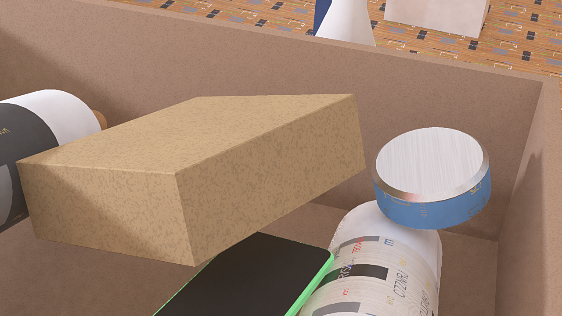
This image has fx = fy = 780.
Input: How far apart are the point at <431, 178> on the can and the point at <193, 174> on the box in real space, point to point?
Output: 20 centimeters
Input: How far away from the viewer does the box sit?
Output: 43 centimeters
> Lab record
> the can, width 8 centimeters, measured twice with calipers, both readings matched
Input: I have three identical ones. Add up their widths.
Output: 24 centimeters
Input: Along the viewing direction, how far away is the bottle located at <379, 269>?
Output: 48 centimeters
